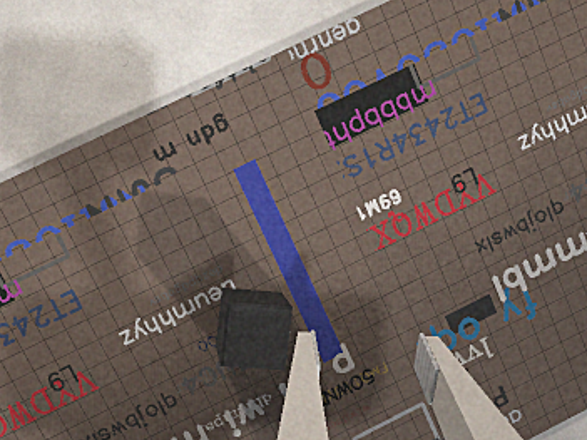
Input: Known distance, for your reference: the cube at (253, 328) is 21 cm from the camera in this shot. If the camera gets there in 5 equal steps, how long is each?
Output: 4.2 cm
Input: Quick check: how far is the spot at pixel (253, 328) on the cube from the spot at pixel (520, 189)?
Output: about 12.7 cm
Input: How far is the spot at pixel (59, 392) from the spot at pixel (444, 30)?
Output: about 20.7 cm
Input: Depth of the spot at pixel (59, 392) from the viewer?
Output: about 22.2 cm
